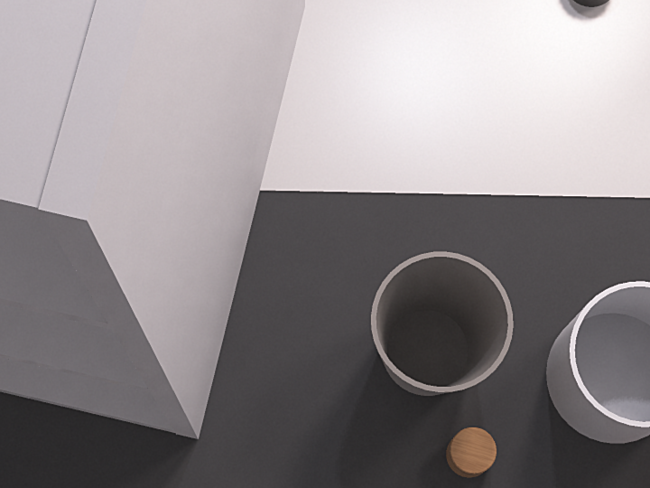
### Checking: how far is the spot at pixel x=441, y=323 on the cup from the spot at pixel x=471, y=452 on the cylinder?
Somewhere around 9.1 centimetres.

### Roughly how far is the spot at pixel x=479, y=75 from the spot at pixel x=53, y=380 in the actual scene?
About 34.9 centimetres, straight-line.

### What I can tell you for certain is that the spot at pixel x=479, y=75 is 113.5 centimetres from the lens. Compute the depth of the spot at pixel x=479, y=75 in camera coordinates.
The answer is 113.5 centimetres.

